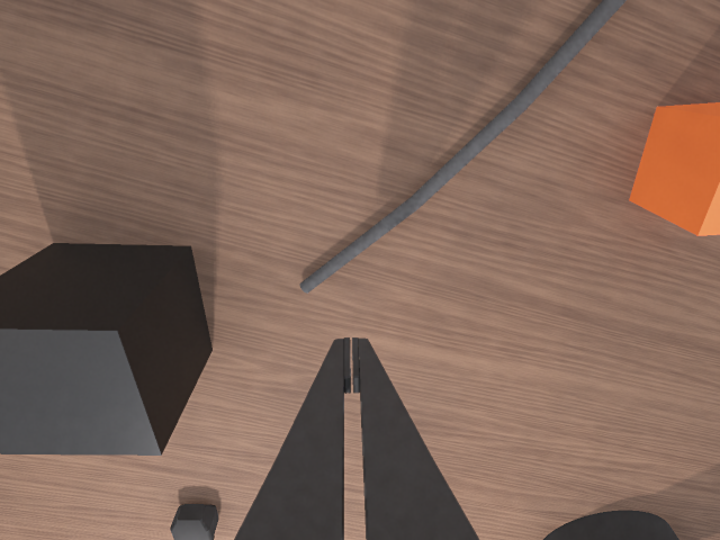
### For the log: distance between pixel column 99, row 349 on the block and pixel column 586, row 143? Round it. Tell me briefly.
Approximately 16 cm.

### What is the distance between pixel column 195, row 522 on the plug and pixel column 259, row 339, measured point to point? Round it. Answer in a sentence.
They're about 13 cm apart.

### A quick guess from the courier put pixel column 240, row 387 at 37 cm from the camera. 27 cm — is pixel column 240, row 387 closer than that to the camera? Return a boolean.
True

